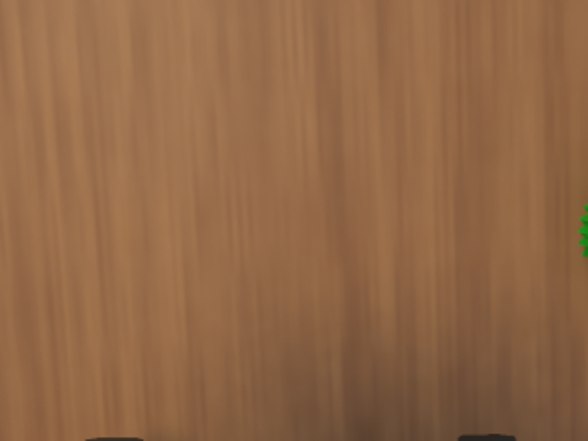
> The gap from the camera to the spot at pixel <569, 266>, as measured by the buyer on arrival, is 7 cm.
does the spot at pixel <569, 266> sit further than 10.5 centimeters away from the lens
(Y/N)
N
